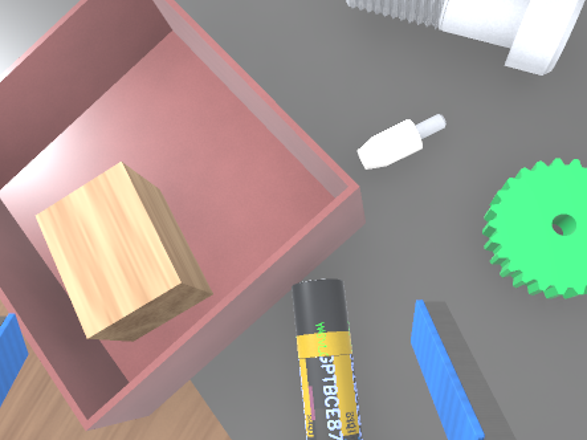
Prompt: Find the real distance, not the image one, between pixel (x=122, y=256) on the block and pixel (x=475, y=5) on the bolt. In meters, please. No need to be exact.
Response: 0.14m

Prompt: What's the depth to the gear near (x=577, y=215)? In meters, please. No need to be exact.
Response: 0.18m

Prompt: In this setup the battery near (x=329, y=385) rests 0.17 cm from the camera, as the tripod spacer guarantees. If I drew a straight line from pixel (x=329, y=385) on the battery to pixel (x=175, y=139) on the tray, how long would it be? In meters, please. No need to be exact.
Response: 0.11m

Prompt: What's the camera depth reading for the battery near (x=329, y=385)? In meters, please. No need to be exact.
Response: That 0.17 cm doesn't fit this picture. I'd estimate 0.17m.

